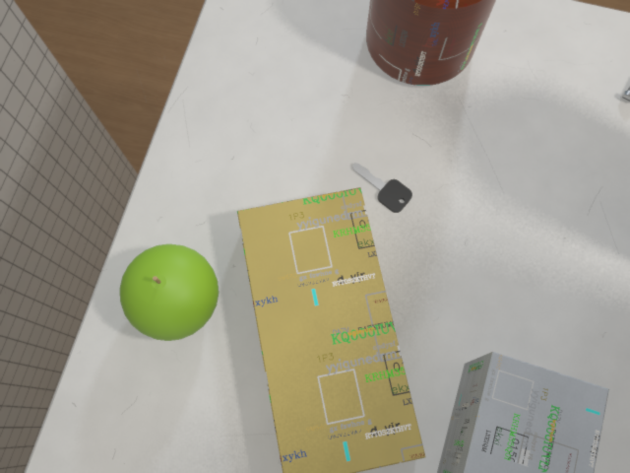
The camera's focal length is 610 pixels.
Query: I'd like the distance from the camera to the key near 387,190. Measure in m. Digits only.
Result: 0.451
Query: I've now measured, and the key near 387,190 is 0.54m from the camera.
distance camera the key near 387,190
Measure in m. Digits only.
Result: 0.54
